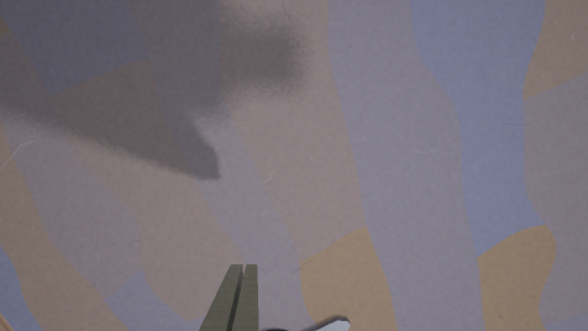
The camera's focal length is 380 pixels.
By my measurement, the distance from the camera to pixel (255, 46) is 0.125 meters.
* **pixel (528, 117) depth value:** 0.13 meters
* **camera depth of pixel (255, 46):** 0.125 meters
